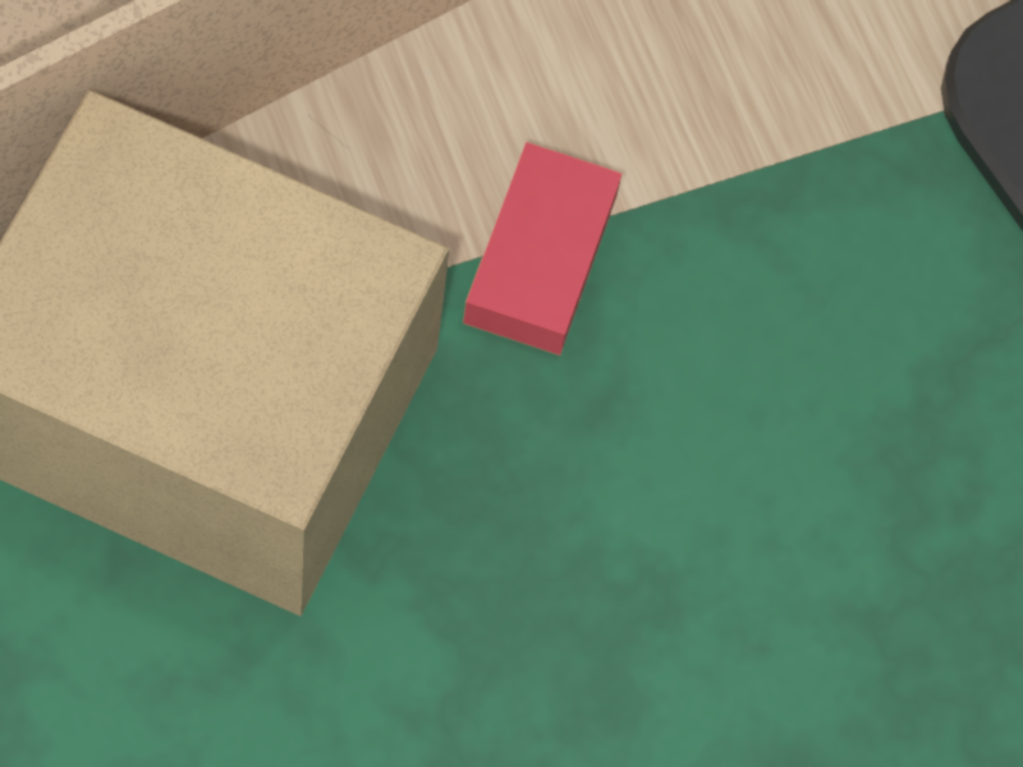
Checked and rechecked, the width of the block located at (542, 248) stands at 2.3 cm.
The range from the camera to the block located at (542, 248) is 71.7 cm.
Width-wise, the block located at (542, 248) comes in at 2.3 cm.
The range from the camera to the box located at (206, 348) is 65.6 cm.
